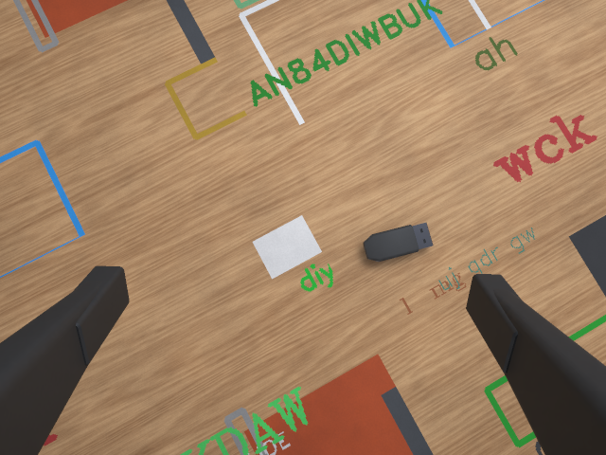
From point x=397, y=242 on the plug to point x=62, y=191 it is 19 cm.
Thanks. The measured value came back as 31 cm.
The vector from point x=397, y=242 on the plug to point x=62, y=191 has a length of 31 cm.
